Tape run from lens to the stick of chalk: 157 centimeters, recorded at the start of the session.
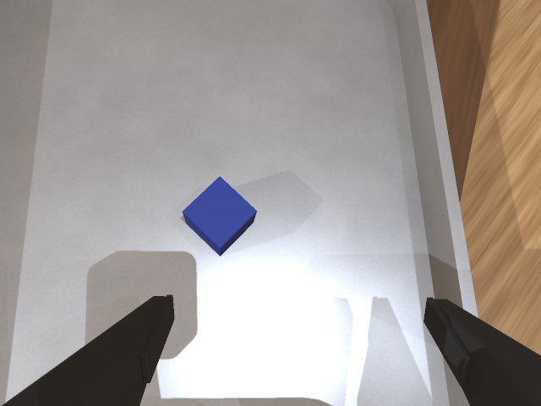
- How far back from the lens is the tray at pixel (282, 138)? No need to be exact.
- about 22 centimeters
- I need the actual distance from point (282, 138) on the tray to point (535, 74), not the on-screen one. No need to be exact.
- about 16 centimeters
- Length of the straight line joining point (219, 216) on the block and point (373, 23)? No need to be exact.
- about 15 centimeters
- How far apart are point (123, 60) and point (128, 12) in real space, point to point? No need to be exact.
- about 3 centimeters
